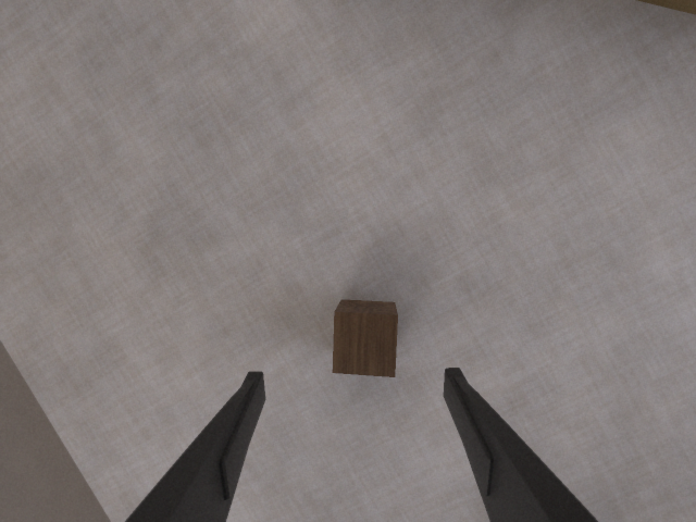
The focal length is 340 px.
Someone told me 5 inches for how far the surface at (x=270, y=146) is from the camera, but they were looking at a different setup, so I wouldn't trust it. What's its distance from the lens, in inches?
6.4 inches

